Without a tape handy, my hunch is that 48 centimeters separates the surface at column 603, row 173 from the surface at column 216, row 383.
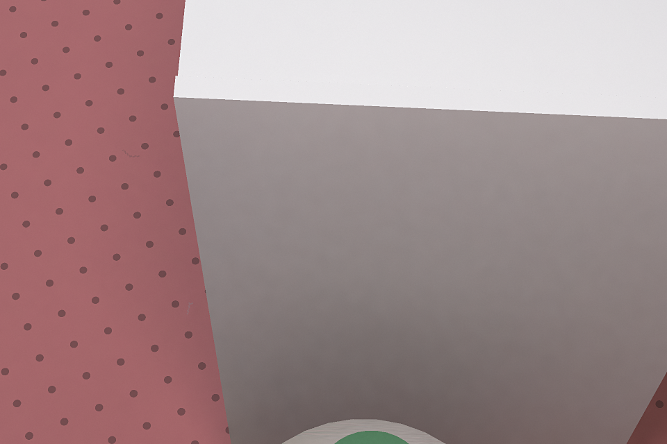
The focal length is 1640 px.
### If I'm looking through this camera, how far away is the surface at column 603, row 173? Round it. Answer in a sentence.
Seen from the camera, the surface at column 603, row 173 lies at a depth of 43 centimeters.

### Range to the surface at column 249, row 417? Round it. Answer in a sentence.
Measured from the camera, the surface at column 249, row 417 is 64 centimeters away.

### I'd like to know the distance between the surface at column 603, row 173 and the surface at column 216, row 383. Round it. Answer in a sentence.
Taking depth into account, the surface at column 603, row 173 and the surface at column 216, row 383 are 36 centimeters apart.

